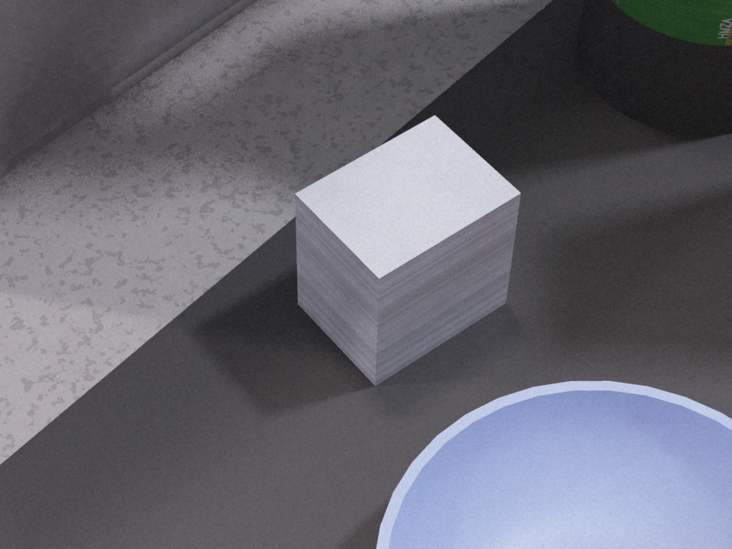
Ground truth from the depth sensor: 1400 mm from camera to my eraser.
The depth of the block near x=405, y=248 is 432 mm.
